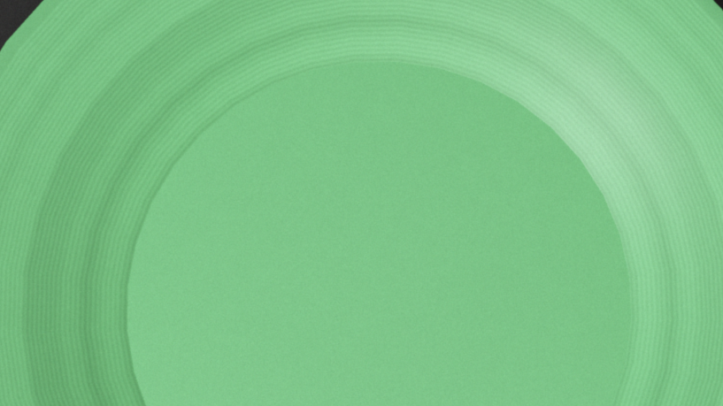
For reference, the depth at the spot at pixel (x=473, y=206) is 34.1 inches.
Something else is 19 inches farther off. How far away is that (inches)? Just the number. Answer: 53.1
